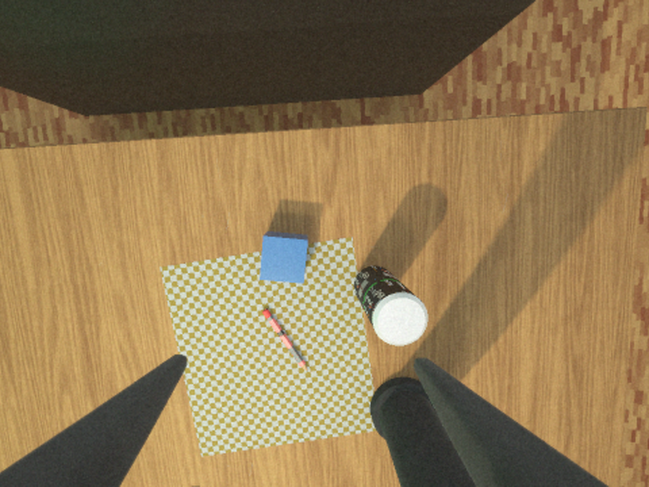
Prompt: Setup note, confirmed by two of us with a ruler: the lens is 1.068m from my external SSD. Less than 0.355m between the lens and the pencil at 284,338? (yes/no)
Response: No

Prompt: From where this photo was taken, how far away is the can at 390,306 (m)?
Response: About 0.342m

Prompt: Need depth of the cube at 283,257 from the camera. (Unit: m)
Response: About 0.412m

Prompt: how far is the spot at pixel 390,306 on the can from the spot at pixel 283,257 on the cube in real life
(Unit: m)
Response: About 0.137m

